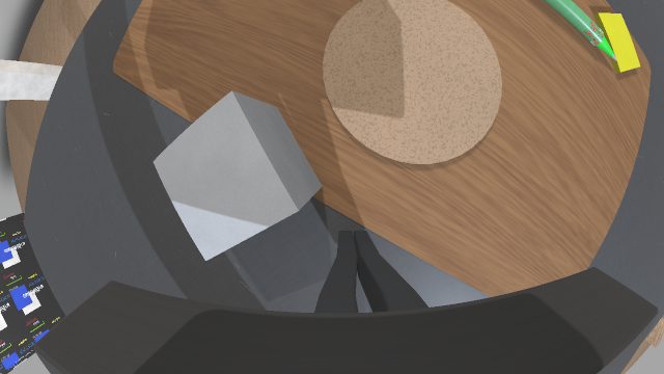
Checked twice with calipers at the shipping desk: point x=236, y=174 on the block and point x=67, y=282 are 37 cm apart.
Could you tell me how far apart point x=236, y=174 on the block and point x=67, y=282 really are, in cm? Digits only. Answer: 37
